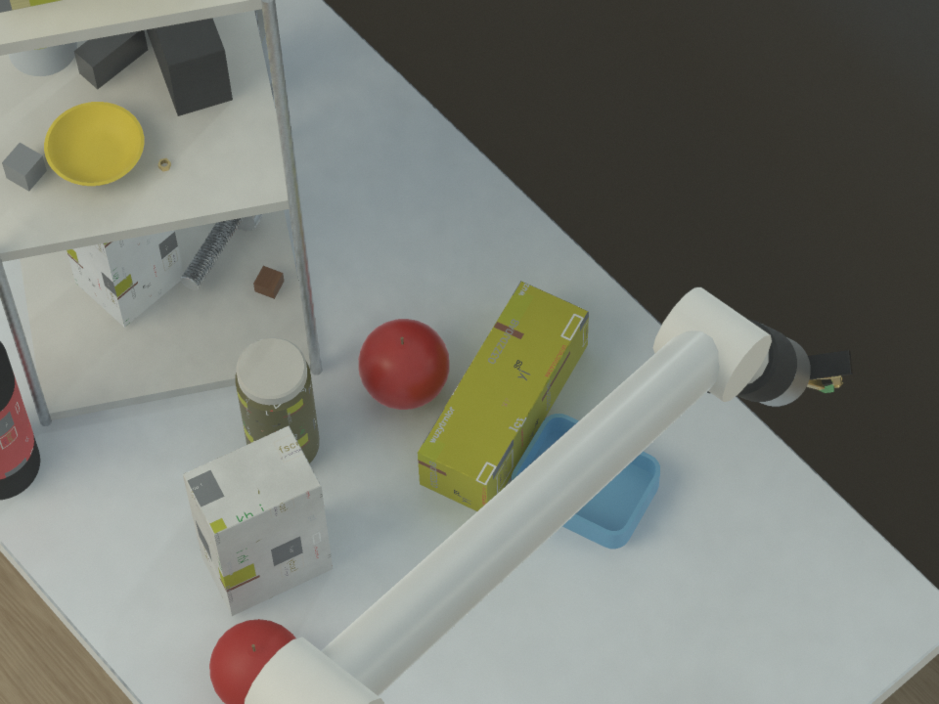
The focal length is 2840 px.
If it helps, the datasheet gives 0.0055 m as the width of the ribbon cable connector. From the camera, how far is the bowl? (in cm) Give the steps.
Real span ≈ 8.3 cm
Endpoints: (44, 144), (143, 144)
Span in pixels = 143 - 44 = 99 px
Depth = focal length · real span / span in pixels = 2840 · 8.3 / 99 = 238.1 cm
